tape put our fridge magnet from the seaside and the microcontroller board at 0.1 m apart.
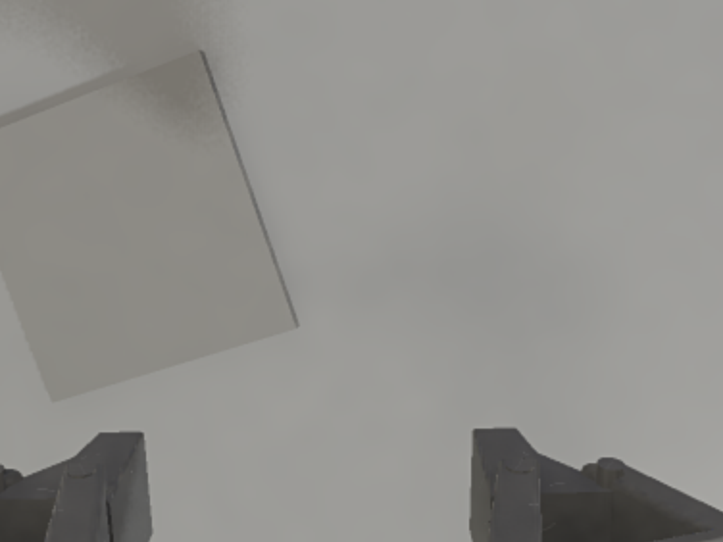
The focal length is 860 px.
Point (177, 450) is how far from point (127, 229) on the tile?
0.076 m

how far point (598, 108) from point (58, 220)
0.171 m

